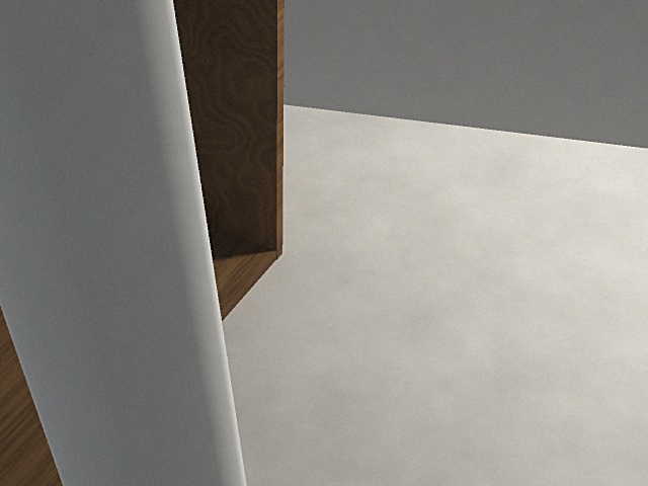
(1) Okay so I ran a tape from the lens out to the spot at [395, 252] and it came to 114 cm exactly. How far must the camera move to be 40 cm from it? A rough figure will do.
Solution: 74 cm
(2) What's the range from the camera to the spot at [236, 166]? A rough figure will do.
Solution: About 109 cm
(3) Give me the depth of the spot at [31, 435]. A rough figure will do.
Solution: About 95 cm
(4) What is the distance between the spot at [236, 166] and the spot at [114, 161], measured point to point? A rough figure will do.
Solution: About 80 cm
